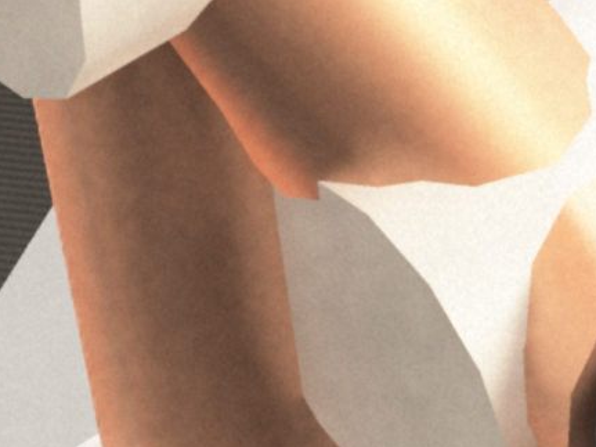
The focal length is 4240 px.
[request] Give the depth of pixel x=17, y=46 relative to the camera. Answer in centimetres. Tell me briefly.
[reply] It's 89.2 centimeters away.
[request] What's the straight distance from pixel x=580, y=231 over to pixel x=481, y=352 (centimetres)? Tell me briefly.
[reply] About 3.3 centimeters.
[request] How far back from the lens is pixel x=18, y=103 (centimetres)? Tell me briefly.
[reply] Depth: 290.8 centimeters.
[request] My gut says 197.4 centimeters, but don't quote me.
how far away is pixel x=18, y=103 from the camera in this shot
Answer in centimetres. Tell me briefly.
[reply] Approximately 290.8 centimeters.
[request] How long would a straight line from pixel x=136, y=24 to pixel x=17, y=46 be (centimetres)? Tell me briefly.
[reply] Looks like 3.5 centimeters.
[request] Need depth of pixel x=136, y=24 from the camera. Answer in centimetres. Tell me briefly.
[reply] I'd estimate 86.9 centimeters.
